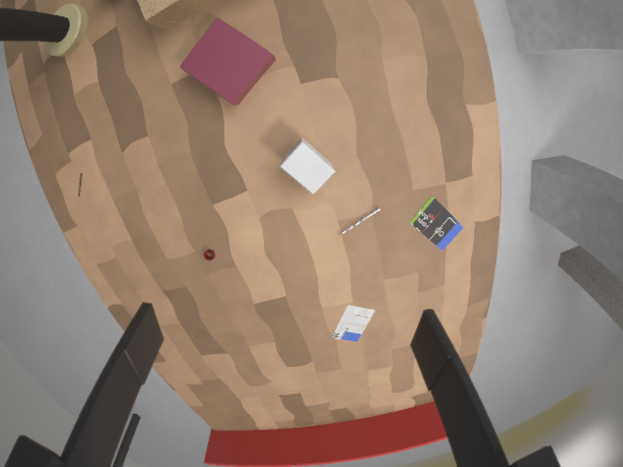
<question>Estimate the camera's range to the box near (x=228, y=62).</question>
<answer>11 in</answer>
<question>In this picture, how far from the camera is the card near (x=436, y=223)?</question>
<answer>16 in</answer>
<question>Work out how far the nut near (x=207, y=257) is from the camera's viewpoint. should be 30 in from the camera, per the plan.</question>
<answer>17 in</answer>
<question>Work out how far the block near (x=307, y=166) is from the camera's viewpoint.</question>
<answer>13 in</answer>
